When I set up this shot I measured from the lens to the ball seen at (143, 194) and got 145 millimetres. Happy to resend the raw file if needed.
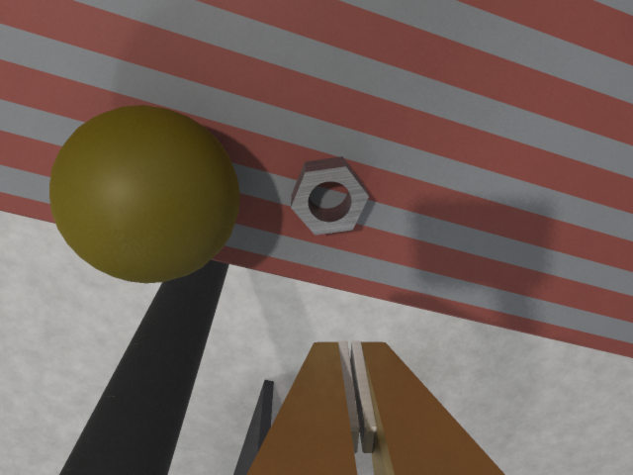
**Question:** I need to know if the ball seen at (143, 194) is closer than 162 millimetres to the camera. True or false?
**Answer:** true

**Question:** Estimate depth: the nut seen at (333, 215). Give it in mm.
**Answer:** approx. 218 millimetres

